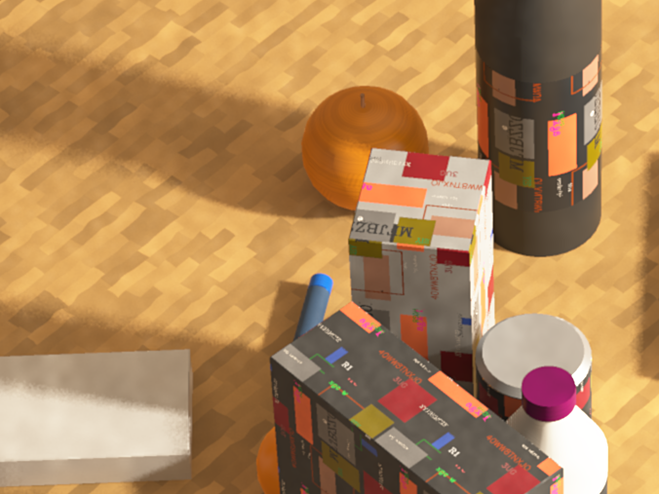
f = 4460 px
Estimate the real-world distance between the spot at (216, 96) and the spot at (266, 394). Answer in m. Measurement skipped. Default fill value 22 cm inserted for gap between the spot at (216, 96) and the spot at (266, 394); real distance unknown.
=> ~0.26 m
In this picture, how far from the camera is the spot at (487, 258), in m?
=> ~2.57 m
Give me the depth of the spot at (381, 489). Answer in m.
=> ~2.4 m
